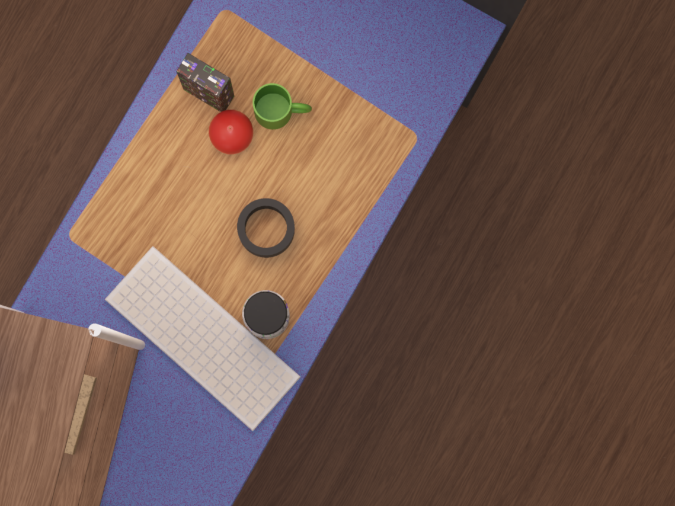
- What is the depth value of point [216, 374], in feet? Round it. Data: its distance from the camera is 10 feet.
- 10 feet
